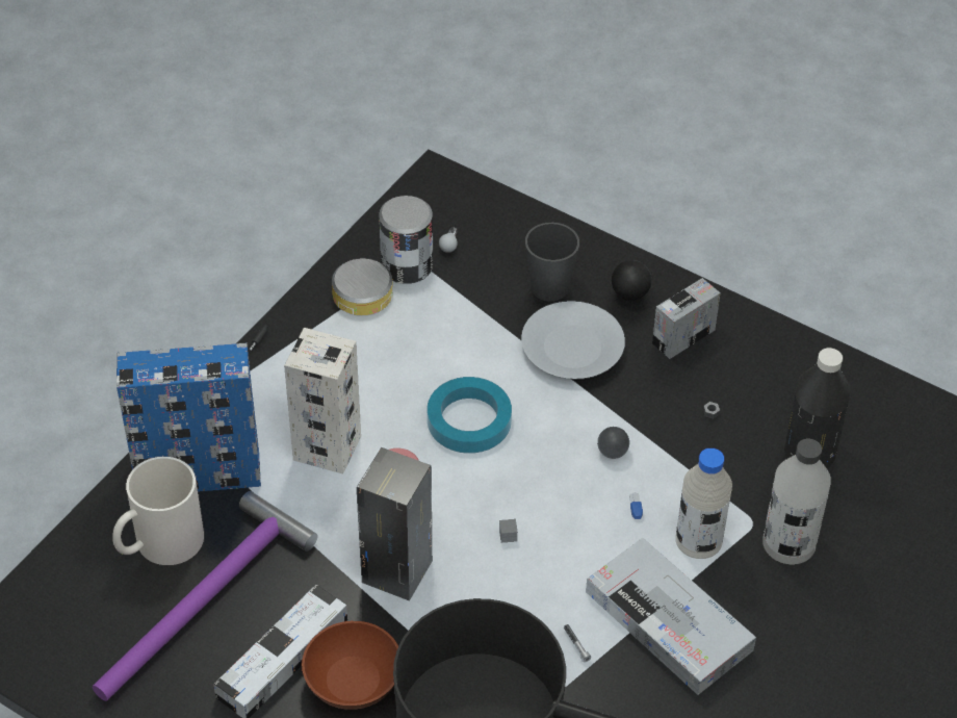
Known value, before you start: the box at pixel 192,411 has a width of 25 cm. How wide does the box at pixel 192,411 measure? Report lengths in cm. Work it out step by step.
True size = 25.0 cm (as stated)
Answer: 25.0 cm
